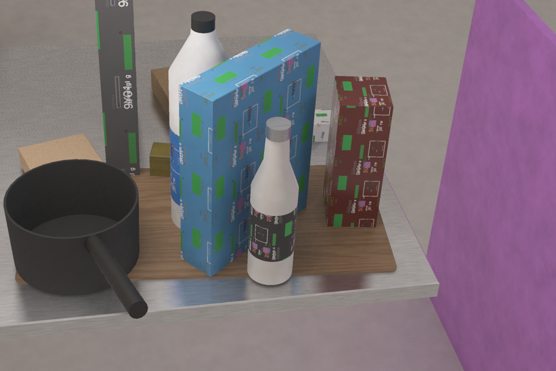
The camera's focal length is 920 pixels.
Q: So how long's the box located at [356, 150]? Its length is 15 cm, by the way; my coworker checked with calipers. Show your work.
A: True span = 15.0 cm (your figure)
There's nothing to calculate: the length is 15.0 cm.
